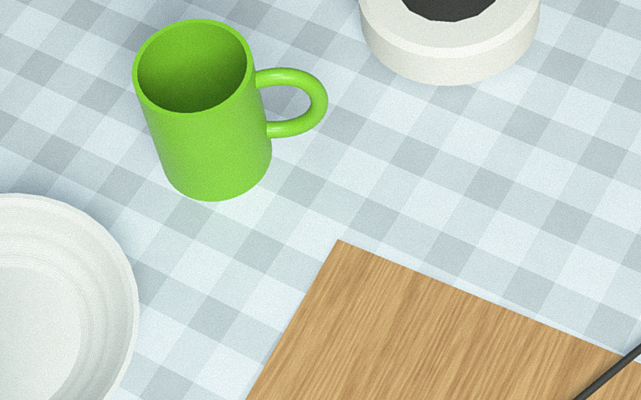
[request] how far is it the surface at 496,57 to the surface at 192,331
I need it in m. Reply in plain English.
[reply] My estimate is 0.235m.
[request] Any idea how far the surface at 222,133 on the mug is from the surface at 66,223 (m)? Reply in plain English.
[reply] Estimated: 0.107m.
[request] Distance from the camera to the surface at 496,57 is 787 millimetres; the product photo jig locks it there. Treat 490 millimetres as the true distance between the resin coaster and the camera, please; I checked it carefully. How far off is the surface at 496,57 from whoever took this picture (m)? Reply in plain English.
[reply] From what you told me, 0.787m.
